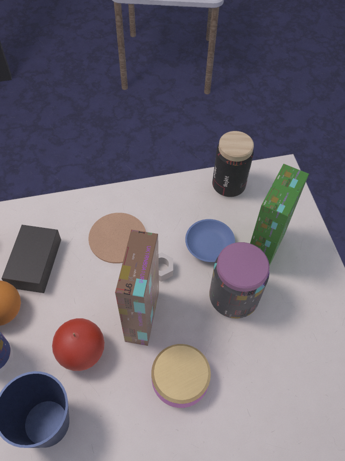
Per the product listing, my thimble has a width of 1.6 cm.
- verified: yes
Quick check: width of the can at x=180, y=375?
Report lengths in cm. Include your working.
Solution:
Distance ≈ 69.0 cm
Endpoints: (151, 375), (210, 375)
Span in pixels = 210 - 151 = 59 px
Focal length ≈ 490 px
Physical span = distance × span in pixels / focal length = 69.0 × 59 / 490 = 8.3 cm
